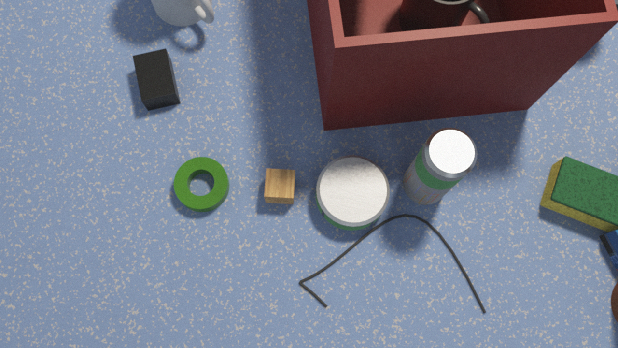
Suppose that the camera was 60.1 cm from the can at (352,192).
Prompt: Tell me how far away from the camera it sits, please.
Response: The range from the camera to the can at (352,192) is 60.1 cm.

